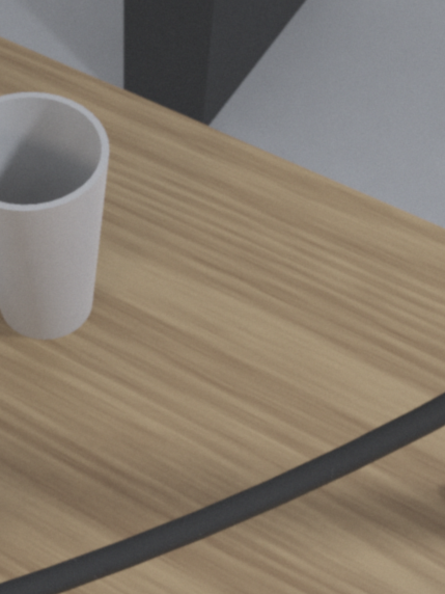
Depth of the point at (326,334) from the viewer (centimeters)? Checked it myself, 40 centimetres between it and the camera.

40 centimetres

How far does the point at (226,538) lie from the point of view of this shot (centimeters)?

~34.2 centimetres

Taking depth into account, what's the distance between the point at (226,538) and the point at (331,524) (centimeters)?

~4 centimetres

